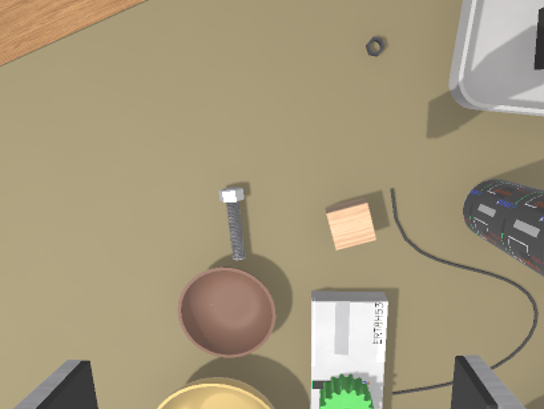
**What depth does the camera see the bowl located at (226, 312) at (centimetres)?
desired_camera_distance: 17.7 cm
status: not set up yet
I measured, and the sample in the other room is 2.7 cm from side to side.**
about 37.4 cm

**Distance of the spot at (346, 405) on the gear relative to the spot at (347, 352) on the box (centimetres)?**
about 4.5 cm

